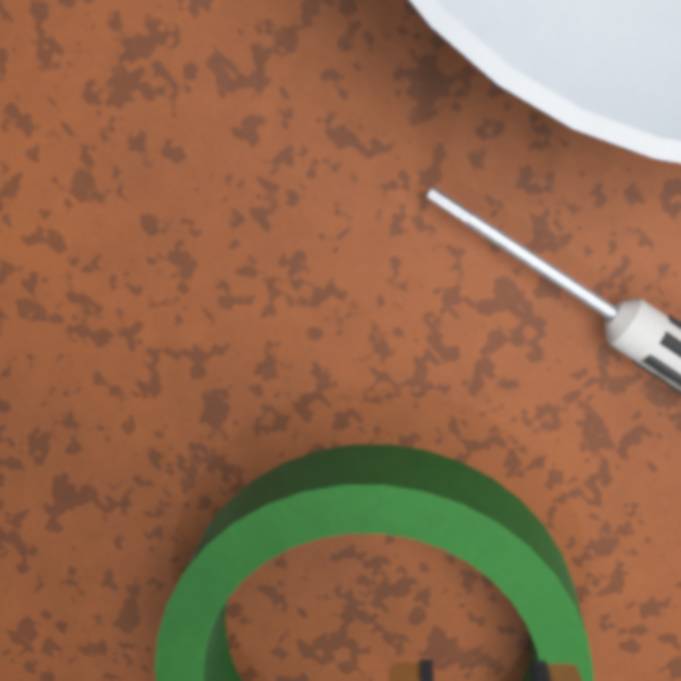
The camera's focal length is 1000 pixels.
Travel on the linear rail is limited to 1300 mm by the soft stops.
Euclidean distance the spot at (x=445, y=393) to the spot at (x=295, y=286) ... 42 mm.
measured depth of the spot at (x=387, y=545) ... 239 mm.
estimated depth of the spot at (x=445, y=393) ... 227 mm.
